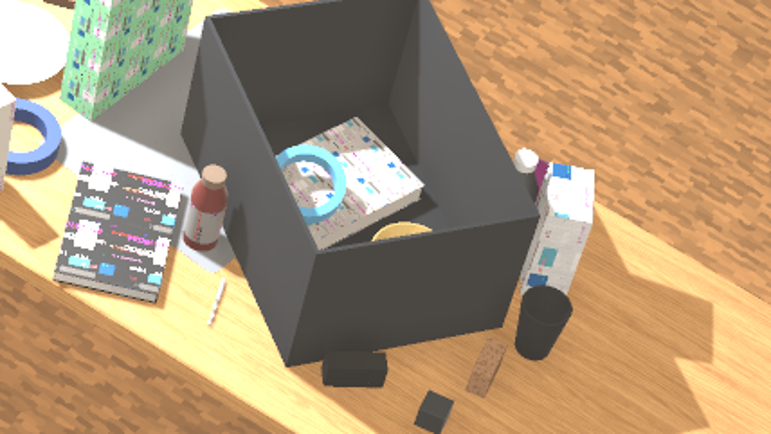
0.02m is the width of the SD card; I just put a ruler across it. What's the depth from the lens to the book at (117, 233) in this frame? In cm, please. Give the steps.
Actual size ≈ 12.8 cm
Opposite edges: (67, 220), (167, 243)
Size in pixels = √((167 − 67)² + (243 − 220)²) = 103 px
Focal length ≈ 3230 px
Depth = focal length × actual size / size in pixels = 3230 × 12.8 / 103 = 401.4 cm
